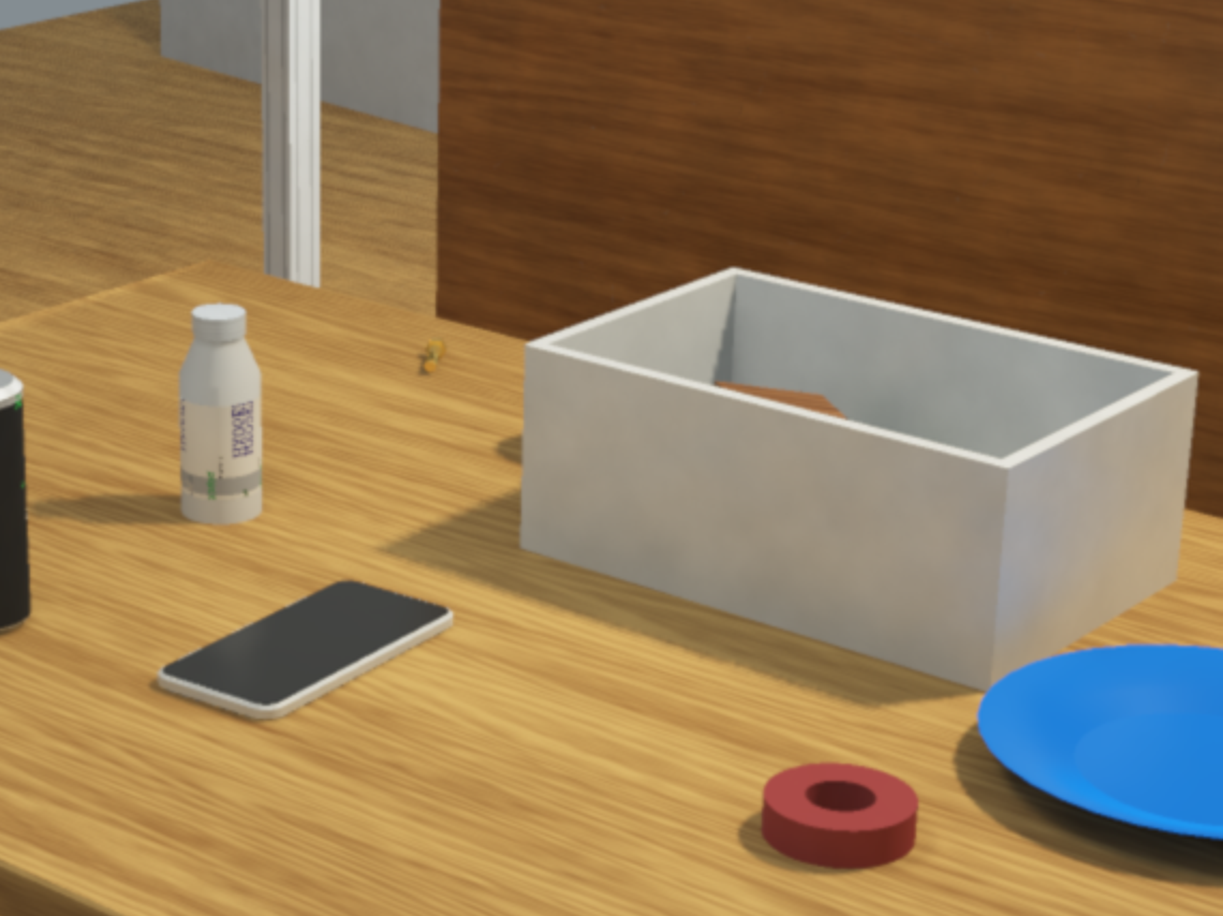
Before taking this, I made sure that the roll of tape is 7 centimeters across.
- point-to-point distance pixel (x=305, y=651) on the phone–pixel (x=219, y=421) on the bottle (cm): 22
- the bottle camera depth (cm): 177
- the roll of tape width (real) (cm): 7
